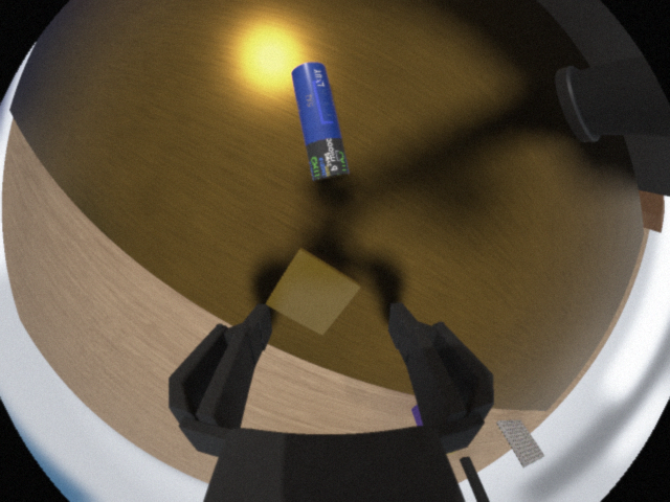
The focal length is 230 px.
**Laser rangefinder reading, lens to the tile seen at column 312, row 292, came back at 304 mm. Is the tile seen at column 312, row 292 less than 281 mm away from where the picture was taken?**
No

